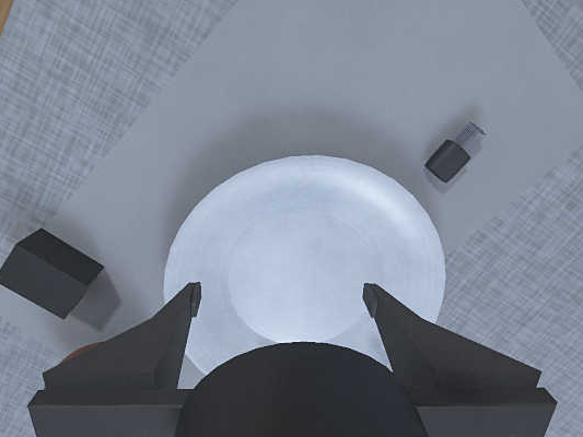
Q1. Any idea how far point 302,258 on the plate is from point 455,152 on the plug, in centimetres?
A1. ~11.2 centimetres

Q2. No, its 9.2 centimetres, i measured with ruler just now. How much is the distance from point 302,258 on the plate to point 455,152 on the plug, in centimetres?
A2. 9.2 centimetres

